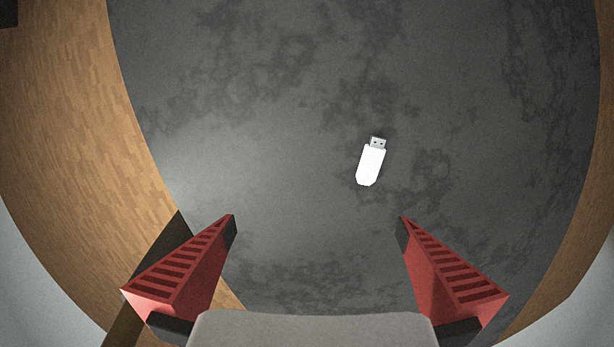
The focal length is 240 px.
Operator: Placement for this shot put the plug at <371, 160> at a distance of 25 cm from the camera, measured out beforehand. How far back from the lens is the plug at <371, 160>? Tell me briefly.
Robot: The camera sees the plug at <371, 160> at a depth of 25 cm.
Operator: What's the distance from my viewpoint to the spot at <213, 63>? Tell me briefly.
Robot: Measured from the camera, the spot at <213, 63> is 22 cm away.
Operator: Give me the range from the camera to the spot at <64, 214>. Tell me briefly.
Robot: The spot at <64, 214> has a depth from the camera of 147 cm.
